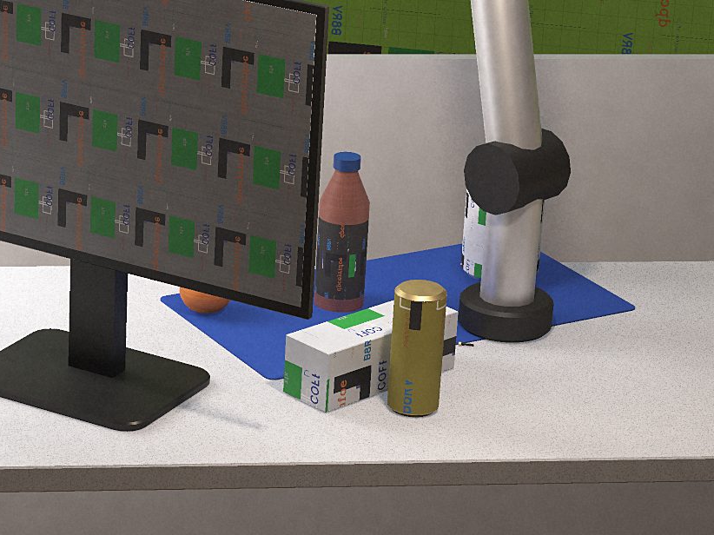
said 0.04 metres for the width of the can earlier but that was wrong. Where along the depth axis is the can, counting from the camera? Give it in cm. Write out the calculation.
Actual size ≈ 5.2 cm
Opposite edges: (391, 346), (442, 350)
Size in pixels = √((442 − 391)² + (350 − 346)²) = 51 px
Focal length ≈ 2860 px
Depth = focal length × actual size / size in pixels = 2860 × 5.2 / 51 = 291.6 cm
